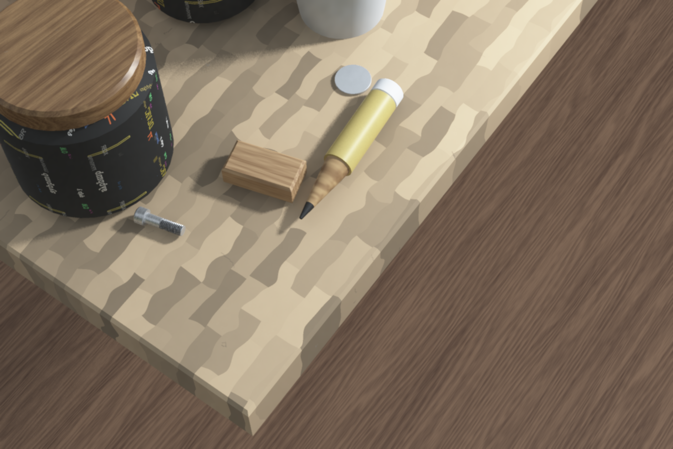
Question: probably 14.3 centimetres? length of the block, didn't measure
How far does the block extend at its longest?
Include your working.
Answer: Depth ≈ 63.8 cm
Edge pixels: (227, 159), (301, 182)
Size in pixels = √((301 - 227)² + (182 - 159)²) = 77 px
Focal length ≈ 1190 px
Actual size = depth · size in pixels / focal length = 63.8 · 77 / 1190 = 4.1 cm
